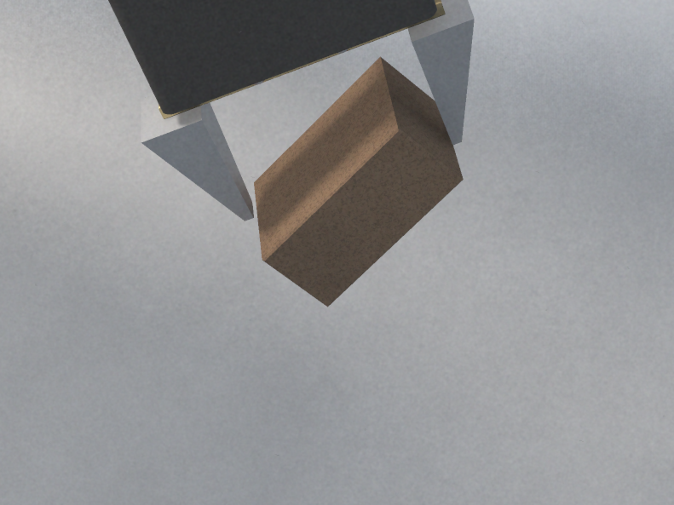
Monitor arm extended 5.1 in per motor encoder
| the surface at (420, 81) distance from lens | 38.9 in |
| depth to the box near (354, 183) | 28 in |
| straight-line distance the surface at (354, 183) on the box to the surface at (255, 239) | 9 in |
